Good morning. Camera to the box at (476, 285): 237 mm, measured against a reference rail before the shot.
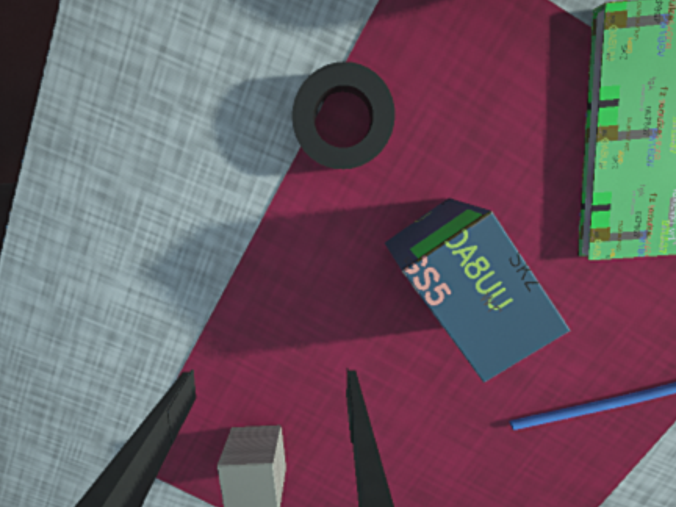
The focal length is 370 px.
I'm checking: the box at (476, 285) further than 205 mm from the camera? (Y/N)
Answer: Y
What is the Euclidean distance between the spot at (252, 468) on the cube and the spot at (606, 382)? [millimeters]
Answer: around 324 mm
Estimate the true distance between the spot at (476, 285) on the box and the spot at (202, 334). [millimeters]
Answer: around 239 mm
